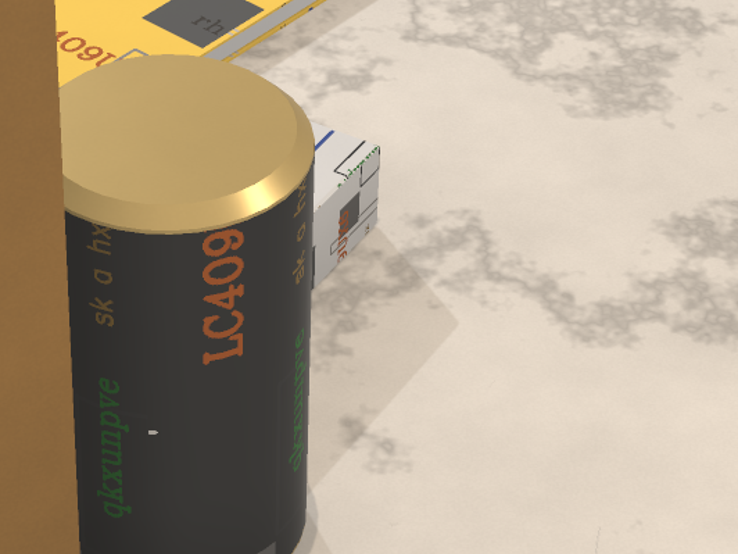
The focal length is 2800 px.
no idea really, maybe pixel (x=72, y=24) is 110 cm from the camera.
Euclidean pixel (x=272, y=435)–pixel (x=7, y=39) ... 17.9 cm
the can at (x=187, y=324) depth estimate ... 61.8 cm
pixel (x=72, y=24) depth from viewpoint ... 86 cm
